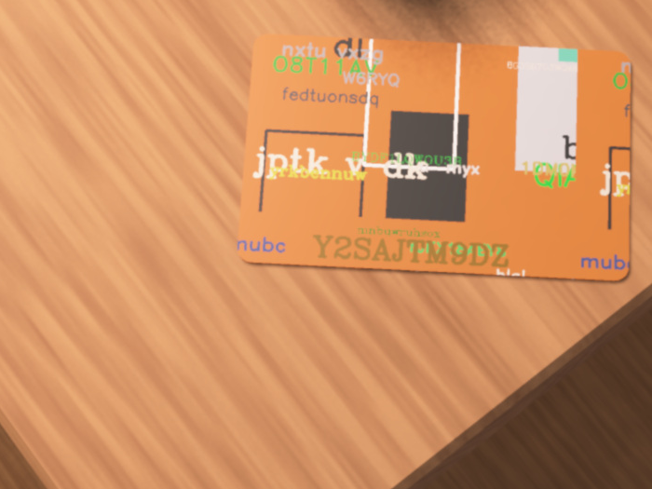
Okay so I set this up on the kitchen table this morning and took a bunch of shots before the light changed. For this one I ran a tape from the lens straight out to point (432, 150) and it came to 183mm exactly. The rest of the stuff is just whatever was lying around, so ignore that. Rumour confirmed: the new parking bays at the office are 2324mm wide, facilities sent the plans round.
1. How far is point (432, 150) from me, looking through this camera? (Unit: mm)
Seen from the camera, point (432, 150) lies at a depth of 183mm.
